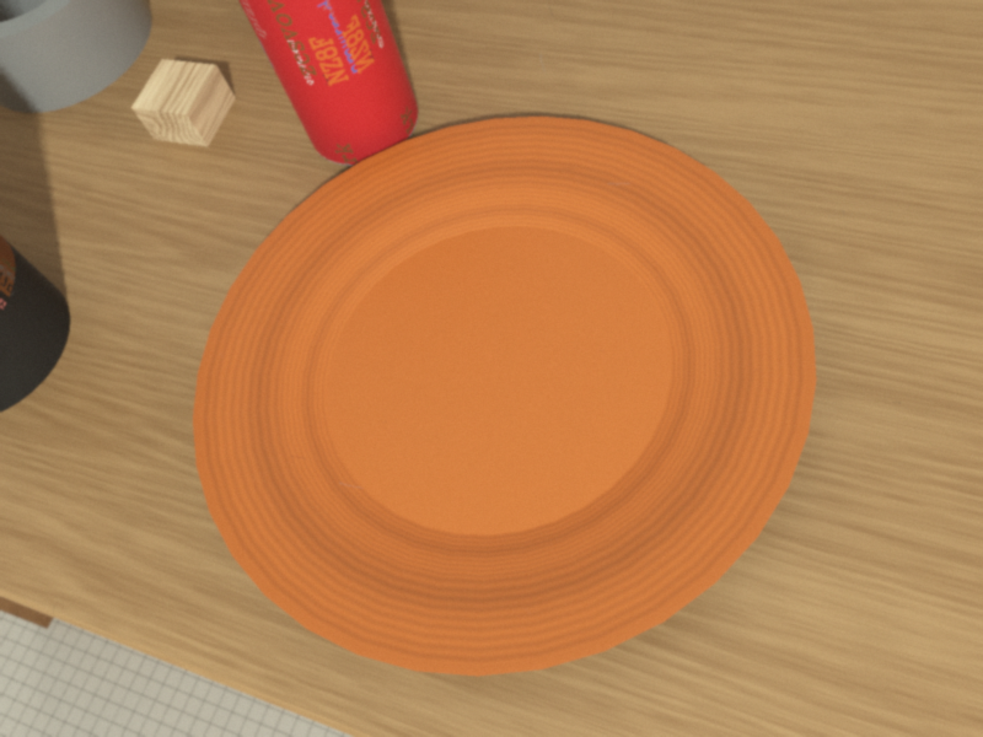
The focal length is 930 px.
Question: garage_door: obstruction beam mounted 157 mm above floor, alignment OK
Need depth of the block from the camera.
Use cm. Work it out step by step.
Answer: Physical span ≈ 3.9 cm
Opposite edges: (148, 81), (220, 122)
Span in the image = √((220 − 148)² + (122 − 81)²) = 83 px
Depth = focal length × physical span ÷ span in the image = 930 × 3.9 ÷ 83 = 43.7 cm
